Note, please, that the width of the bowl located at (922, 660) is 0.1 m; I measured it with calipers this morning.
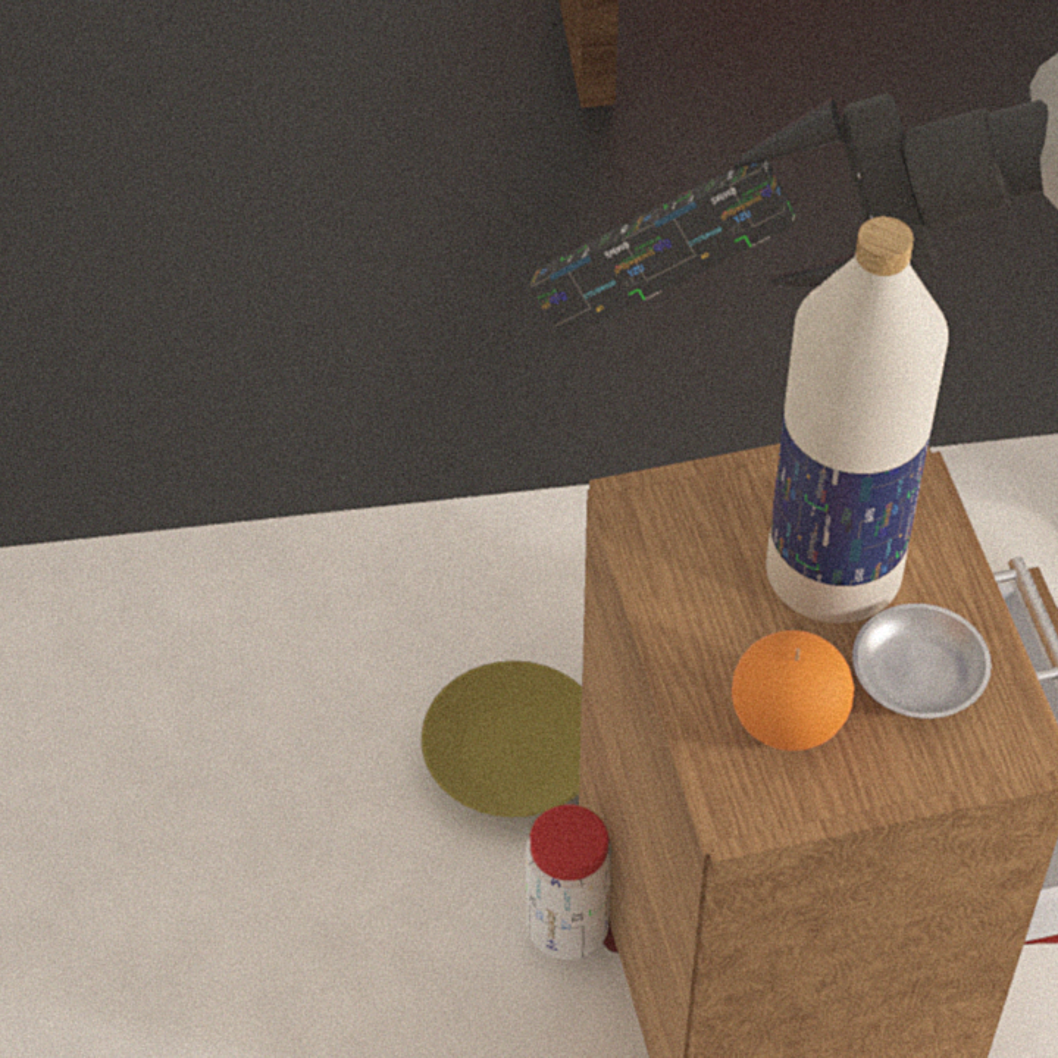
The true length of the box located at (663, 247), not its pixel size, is 0.24 m.
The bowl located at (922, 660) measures 0.1 m across.
